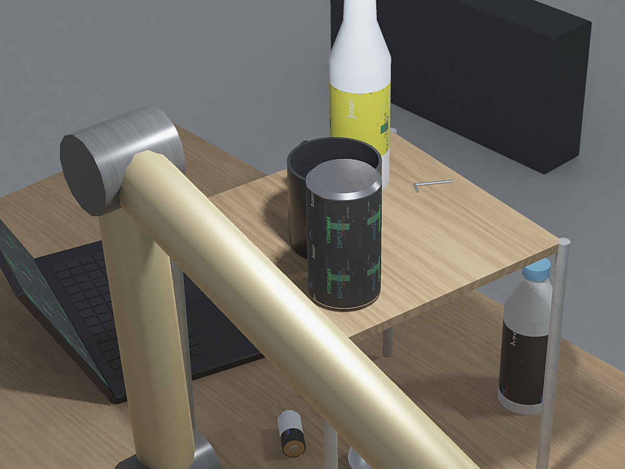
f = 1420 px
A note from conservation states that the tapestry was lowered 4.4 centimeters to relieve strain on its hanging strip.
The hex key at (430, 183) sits 144.2 centimeters from the camera.
